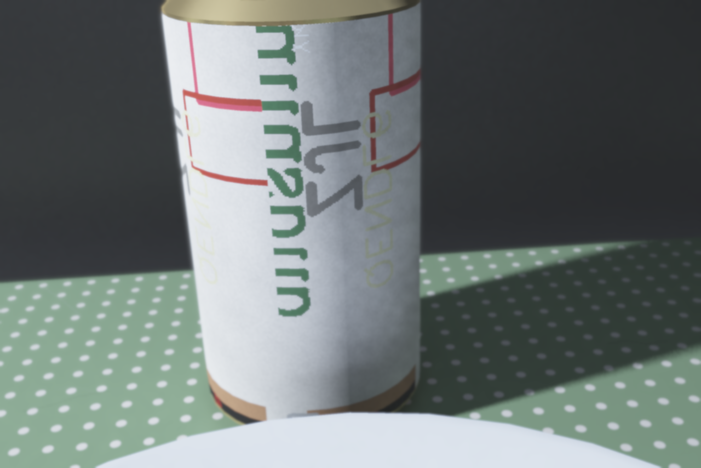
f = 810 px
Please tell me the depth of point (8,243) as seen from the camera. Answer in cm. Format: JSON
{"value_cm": 36.7}

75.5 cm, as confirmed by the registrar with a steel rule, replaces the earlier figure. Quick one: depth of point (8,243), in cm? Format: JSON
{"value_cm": 75.5}

